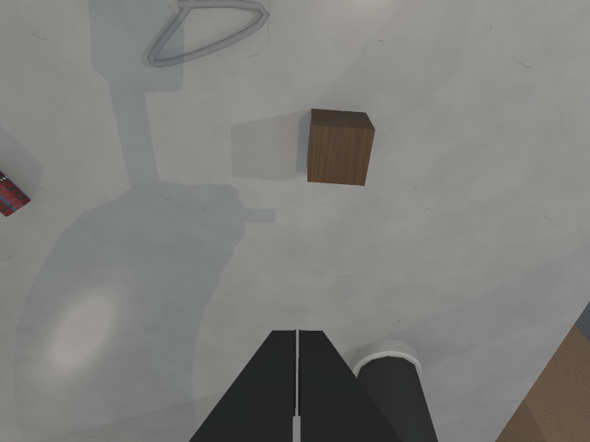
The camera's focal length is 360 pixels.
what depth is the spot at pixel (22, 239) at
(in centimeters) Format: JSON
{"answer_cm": 38.4}
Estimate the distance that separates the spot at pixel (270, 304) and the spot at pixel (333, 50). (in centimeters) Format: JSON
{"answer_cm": 28.3}
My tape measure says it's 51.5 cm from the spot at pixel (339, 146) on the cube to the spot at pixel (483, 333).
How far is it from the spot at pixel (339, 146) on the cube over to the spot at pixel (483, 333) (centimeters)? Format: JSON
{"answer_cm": 51.5}
